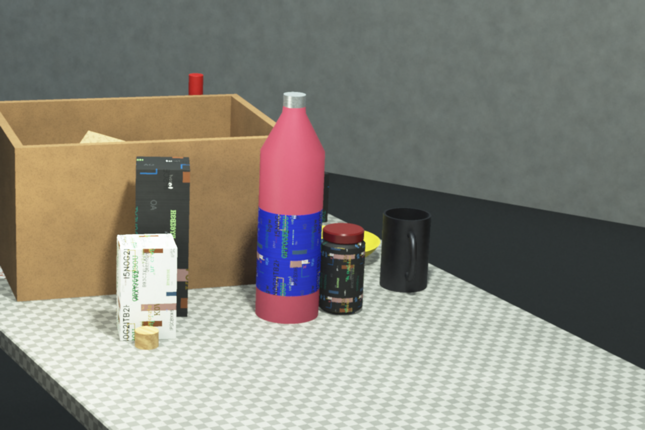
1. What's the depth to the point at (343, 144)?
The camera is 5.67 meters from the point at (343, 144).
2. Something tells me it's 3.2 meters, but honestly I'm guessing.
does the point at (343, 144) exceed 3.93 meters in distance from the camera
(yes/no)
yes
